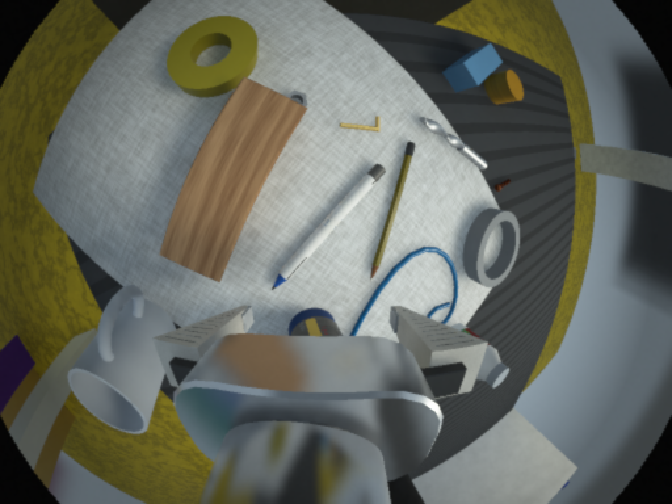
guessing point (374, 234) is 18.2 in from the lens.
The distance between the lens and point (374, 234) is 8.1 in.
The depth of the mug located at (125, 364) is 3.7 in.
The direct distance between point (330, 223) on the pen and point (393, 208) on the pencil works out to 2.3 in.
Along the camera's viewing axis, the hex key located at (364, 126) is 6.7 in out.
